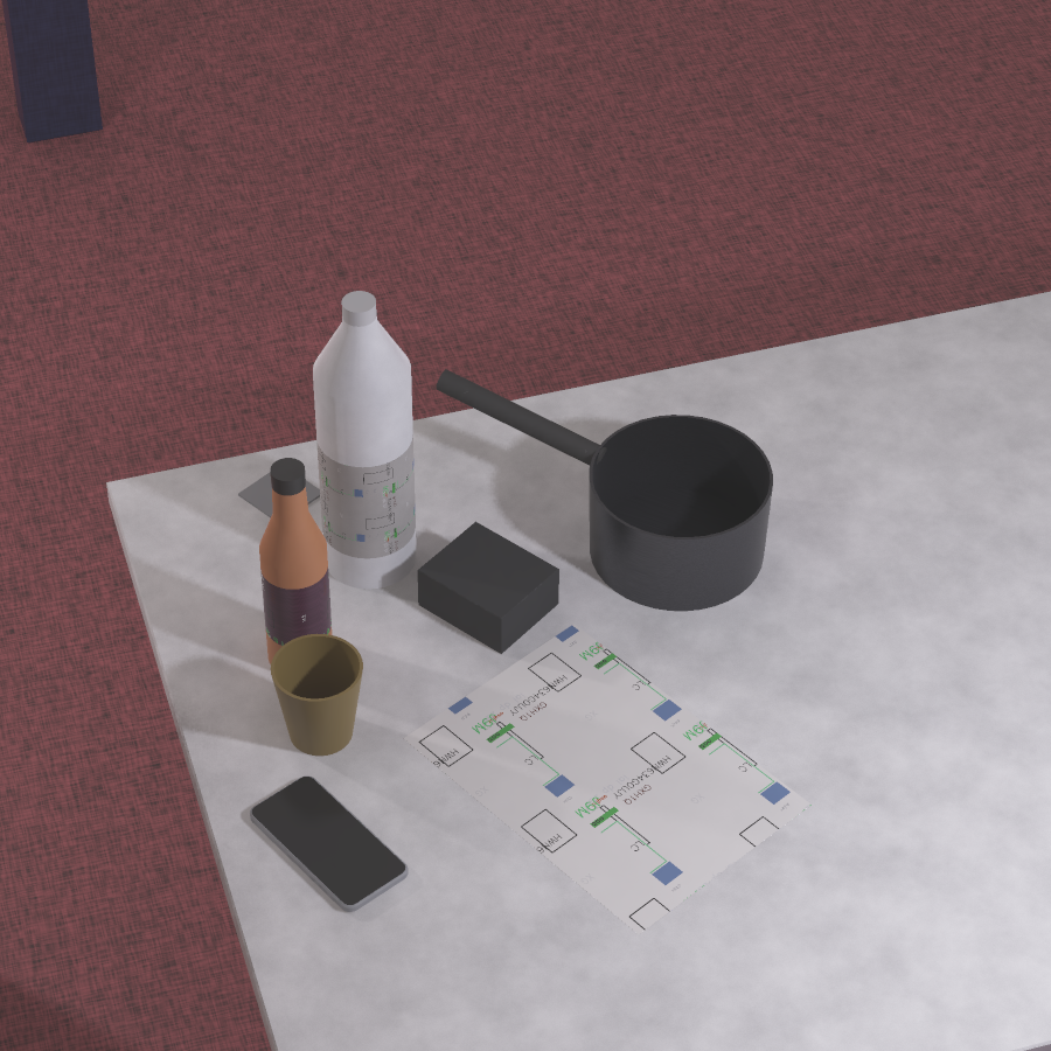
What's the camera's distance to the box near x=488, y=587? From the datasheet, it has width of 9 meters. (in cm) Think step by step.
9 meters can't be right, so I'll go by the picture.
Physical span ~ 11.3 cm
Opposite edges: (435, 555), (541, 618)
Apparent span = sqrt((541 - 435)**2 + (618 - 555)**2) = 123 px
Focal length ~ 2840 px
Depth = focal length * physical span / apparent span = 2840 * 11.3 / 123 = 260.9 cm
